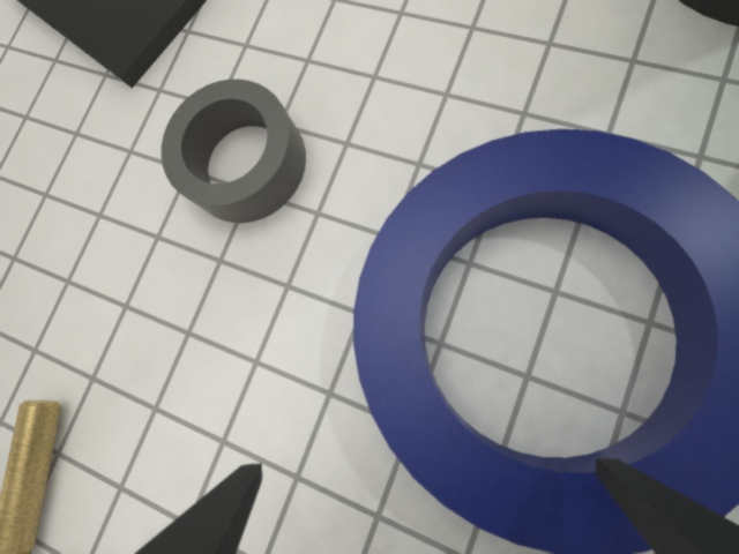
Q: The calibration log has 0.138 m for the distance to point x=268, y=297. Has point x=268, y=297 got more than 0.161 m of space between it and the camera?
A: No.
